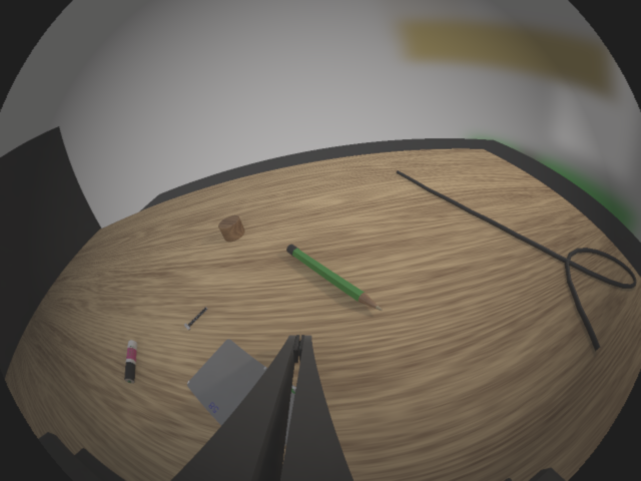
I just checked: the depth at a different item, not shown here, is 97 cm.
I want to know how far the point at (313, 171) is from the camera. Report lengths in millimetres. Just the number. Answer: 411
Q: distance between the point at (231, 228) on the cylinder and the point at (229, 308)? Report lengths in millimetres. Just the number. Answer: 110
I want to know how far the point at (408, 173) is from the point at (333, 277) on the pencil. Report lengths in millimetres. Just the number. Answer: 260
